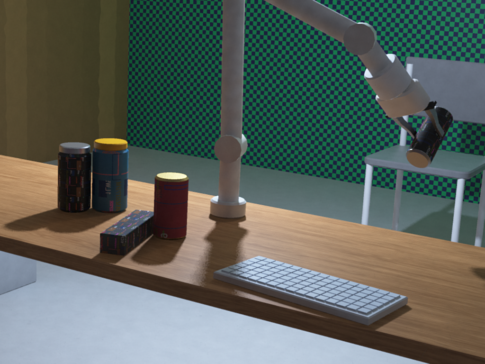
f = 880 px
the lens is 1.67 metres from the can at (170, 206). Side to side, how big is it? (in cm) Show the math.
Depth = 167.0 cm, as given
Edges: (154, 205), (187, 206)
Size in pixels = sqrt((187 - 154)^2 + (206 - 205)^2) = 33 px
True size = depth * size in pixels / focal length = 167.0 * 33 / 880 = 6.3 cm
